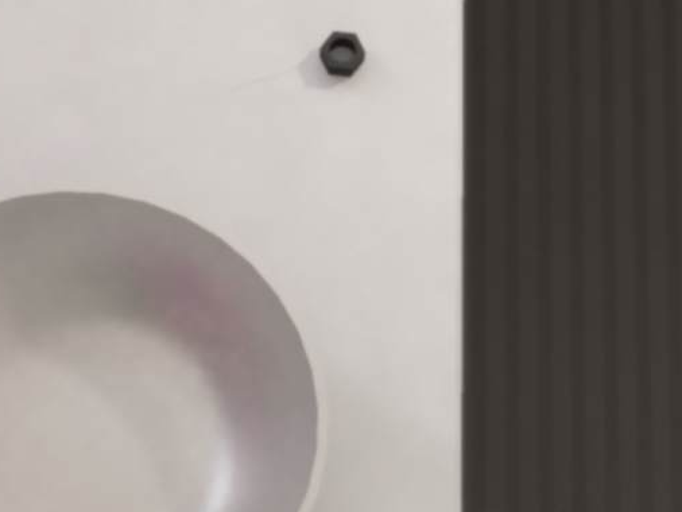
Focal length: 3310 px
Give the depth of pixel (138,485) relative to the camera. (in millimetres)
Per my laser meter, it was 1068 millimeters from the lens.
1068 millimeters.
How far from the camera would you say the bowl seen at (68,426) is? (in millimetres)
Around 1075 millimeters.
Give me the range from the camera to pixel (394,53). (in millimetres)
Around 1139 millimeters.
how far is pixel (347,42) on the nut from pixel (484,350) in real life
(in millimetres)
Around 718 millimeters.
